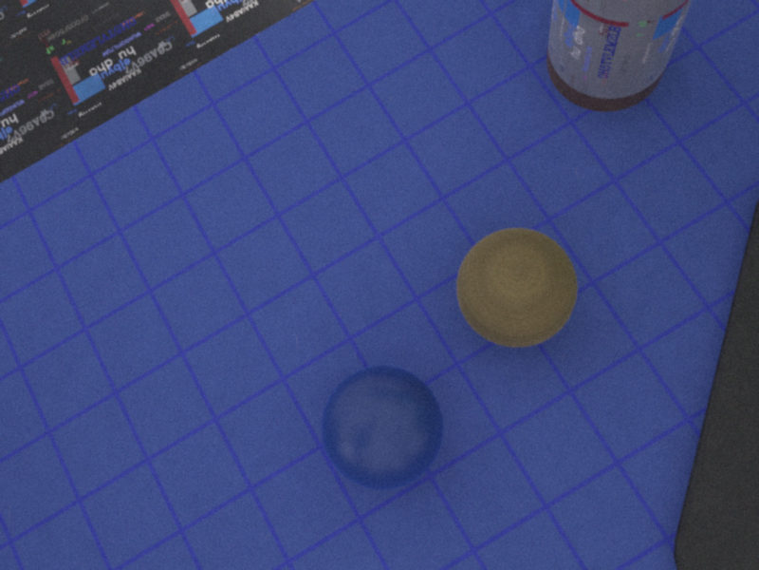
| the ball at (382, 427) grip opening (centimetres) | 5.4 |
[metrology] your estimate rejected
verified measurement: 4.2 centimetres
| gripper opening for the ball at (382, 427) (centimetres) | 4.2 |
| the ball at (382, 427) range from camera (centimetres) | 28.3 |
